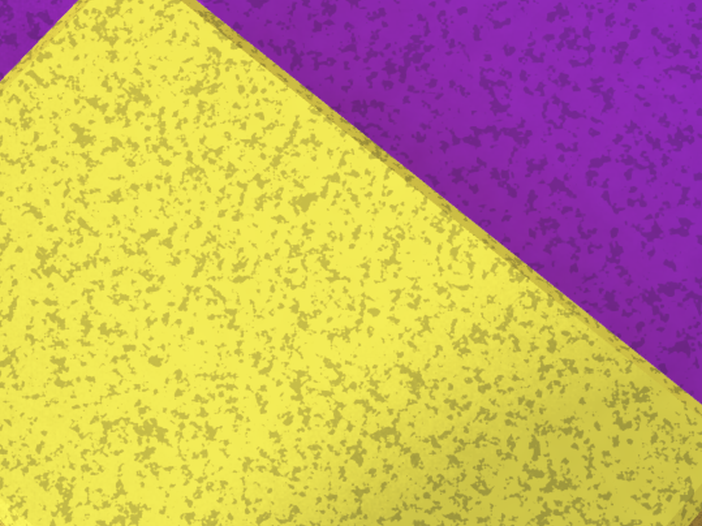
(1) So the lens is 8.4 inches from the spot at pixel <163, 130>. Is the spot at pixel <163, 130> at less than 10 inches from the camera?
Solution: yes
